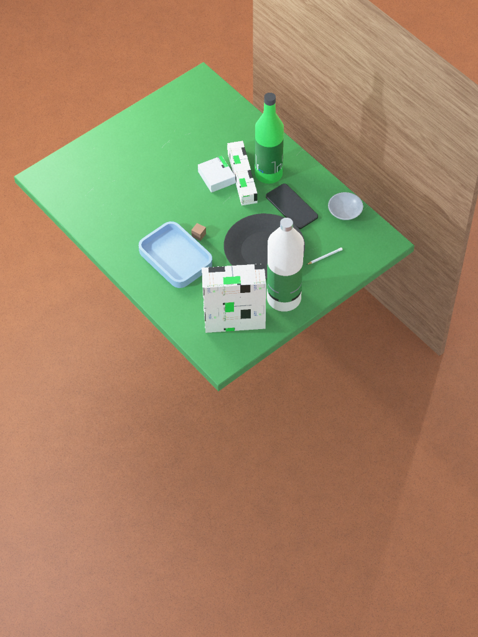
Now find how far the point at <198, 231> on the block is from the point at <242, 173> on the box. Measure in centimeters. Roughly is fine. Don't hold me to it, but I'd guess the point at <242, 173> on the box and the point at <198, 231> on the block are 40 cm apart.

~22 cm

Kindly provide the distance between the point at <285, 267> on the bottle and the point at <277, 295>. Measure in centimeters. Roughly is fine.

~13 cm

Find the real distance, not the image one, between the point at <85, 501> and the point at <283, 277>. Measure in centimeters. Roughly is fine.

~106 cm

